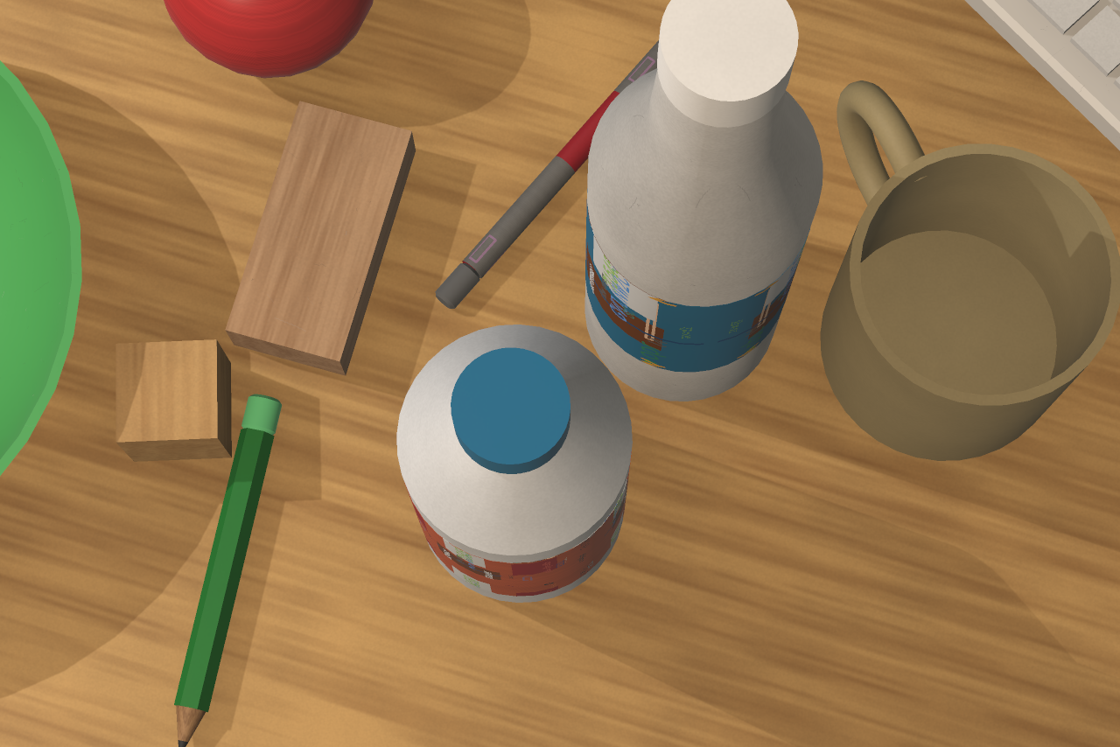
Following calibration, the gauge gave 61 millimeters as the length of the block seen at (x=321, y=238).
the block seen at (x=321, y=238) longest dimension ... 61 millimeters.
